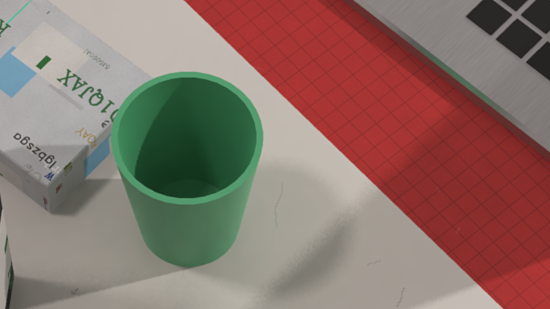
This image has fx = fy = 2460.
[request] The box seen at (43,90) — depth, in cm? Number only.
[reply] 115.8
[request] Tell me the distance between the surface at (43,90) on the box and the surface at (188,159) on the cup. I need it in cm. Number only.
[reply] 7.6
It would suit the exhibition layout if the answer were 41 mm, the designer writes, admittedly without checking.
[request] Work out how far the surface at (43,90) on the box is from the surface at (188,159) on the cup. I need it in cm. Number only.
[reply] 7.6
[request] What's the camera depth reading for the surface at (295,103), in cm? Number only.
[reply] 119
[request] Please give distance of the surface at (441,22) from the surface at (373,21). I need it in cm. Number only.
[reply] 3.4
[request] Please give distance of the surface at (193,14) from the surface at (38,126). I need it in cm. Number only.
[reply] 10.9
